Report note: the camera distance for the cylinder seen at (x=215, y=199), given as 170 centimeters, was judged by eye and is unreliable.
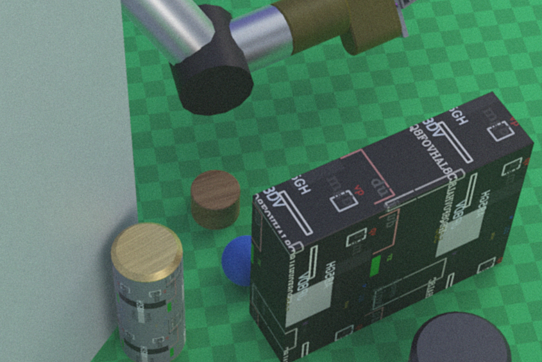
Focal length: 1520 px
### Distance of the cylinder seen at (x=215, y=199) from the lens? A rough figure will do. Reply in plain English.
Around 128 centimeters.

